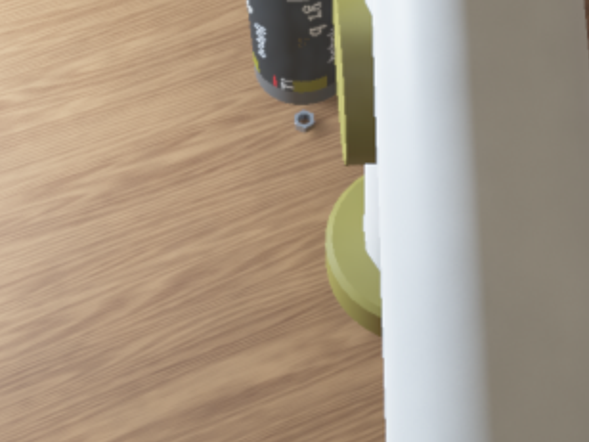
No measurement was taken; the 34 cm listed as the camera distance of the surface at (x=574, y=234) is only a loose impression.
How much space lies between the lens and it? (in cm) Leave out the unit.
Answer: 31.6
